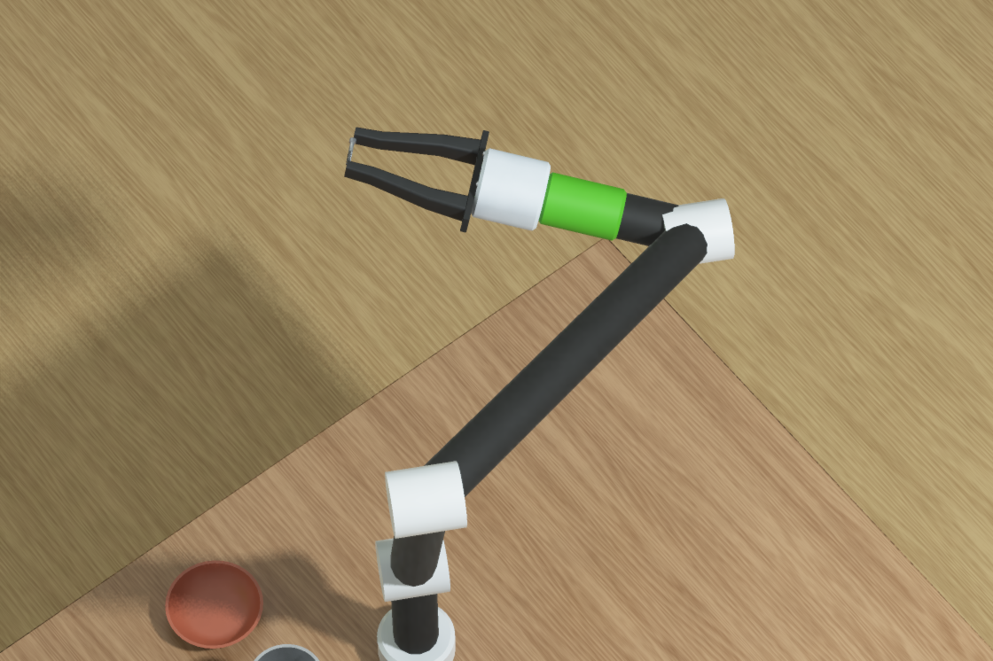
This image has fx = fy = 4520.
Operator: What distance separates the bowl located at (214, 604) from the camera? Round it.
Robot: 4.3 m
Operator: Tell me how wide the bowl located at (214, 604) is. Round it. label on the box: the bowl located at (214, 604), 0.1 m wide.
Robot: 0.1 m
